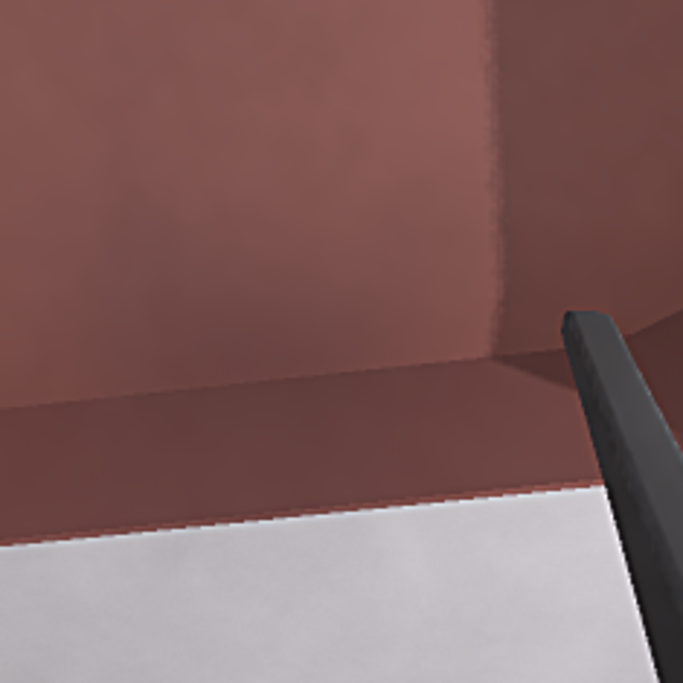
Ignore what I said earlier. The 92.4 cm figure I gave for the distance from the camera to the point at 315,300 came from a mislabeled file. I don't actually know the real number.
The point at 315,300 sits 29 cm from the camera.
